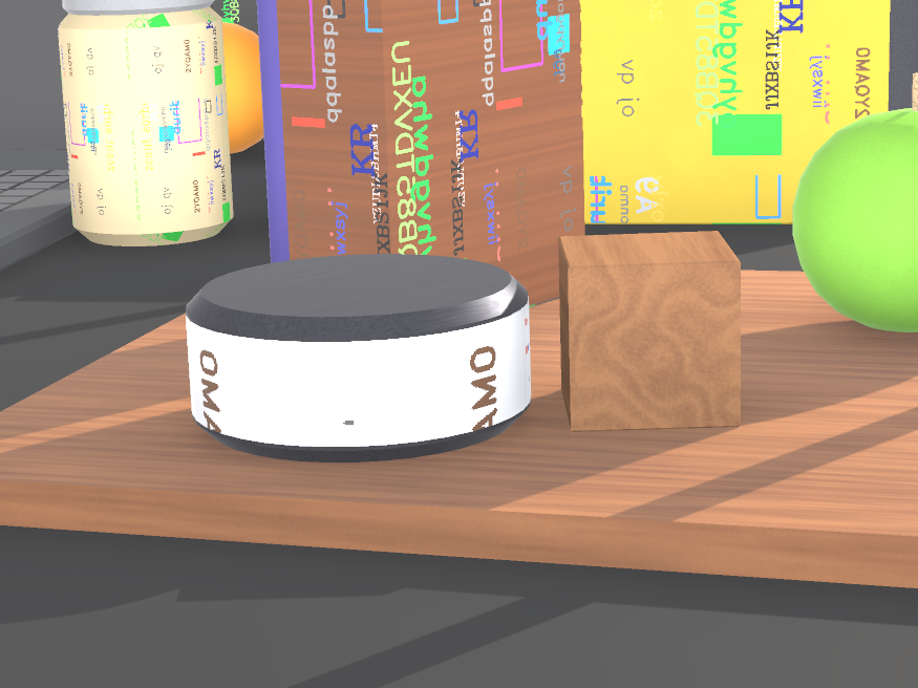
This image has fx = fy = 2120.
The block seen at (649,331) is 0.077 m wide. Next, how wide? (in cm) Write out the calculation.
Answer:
Physical span ≈ 7.7 cm (given)
There's nothing to calculate: the width is 7.7 cm.
